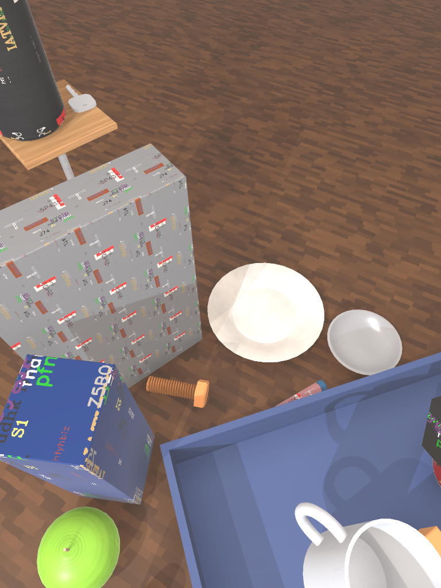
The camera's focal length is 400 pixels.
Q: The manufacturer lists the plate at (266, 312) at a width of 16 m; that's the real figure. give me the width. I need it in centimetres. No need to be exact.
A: I think there's been a mix-up: it looks like 16 centimetres, not 16 m.
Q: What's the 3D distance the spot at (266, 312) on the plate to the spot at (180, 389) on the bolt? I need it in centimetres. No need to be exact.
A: My estimate is 17 centimetres.
